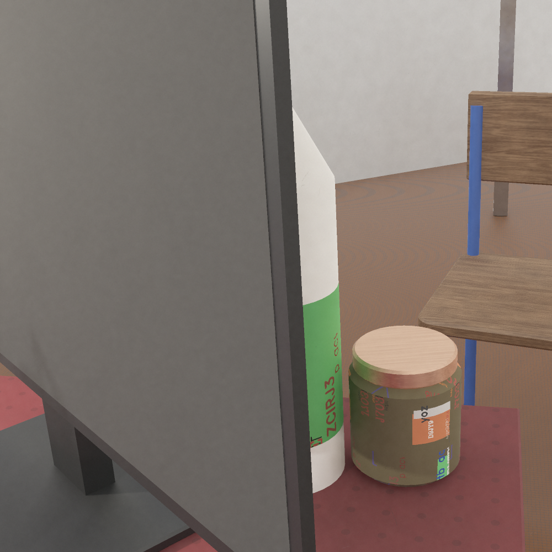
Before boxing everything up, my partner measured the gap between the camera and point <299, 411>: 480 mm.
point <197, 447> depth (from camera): 582 mm
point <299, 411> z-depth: 480 mm
